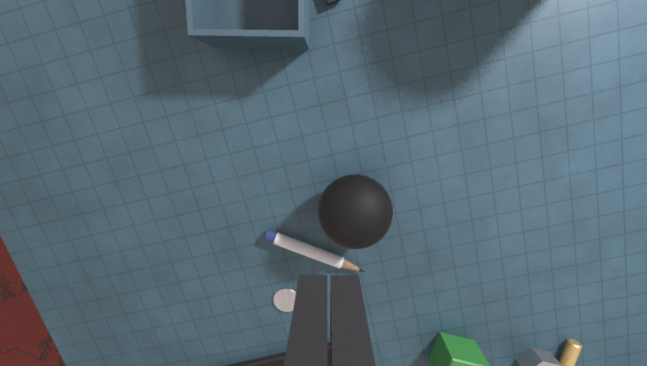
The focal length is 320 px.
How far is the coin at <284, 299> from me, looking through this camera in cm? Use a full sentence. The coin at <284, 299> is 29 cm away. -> The camera is separated from the coin at <284, 299> by 29 cm.
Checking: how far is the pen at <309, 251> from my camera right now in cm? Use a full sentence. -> The camera sees the pen at <309, 251> at a depth of 27 cm.
